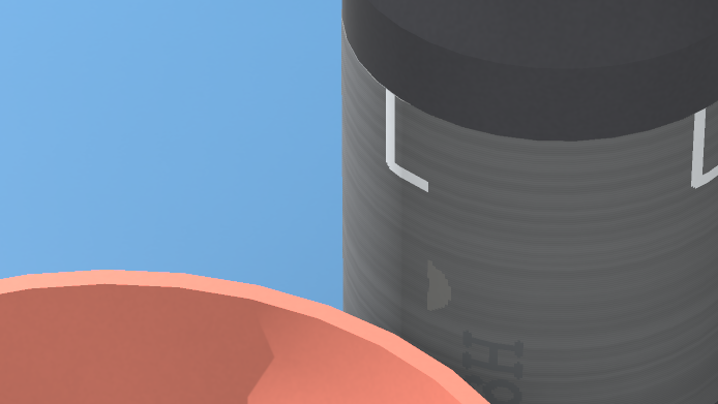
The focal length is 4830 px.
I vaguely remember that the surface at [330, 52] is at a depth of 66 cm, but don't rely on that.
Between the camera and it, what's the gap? Approximately 72.9 cm.
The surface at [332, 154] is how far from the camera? 70.9 cm from the camera.
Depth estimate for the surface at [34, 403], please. 64.1 cm.
